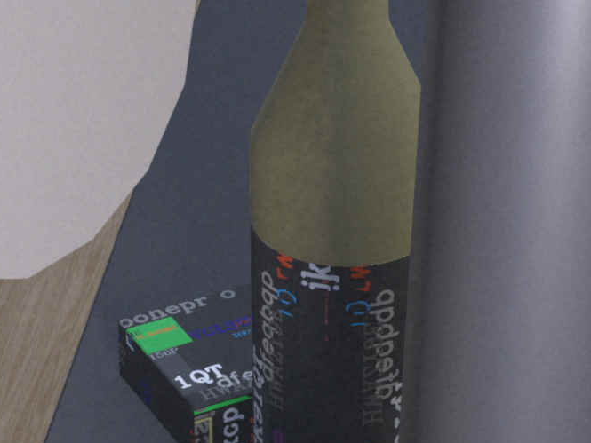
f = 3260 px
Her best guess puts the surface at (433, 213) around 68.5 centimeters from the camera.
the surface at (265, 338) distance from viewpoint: 130 centimeters
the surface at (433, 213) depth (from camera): 99.8 centimeters
